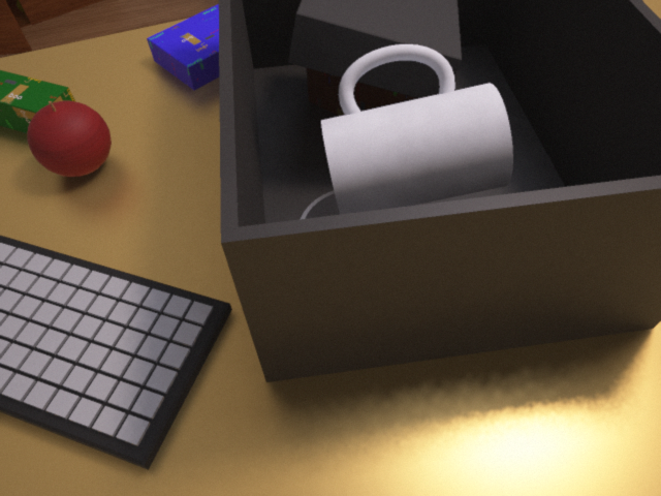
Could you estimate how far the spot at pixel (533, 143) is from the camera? 0.528 metres
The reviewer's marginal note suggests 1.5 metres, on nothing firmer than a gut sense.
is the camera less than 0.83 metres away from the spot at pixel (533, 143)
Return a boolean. True
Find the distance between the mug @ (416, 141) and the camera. 0.32 metres
